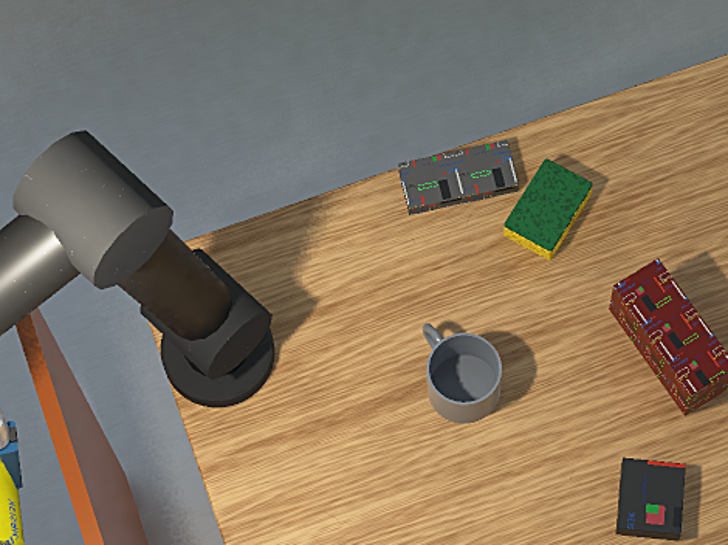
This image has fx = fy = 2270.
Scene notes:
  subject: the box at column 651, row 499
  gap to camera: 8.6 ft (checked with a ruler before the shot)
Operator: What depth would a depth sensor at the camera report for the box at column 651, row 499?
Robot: I'll go with the given 8.6 ft.
